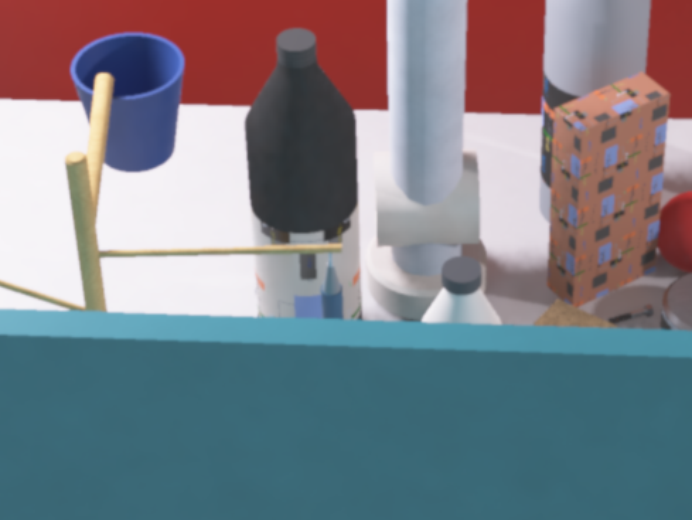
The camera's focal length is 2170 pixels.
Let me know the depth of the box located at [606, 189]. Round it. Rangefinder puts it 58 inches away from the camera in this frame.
58 inches.

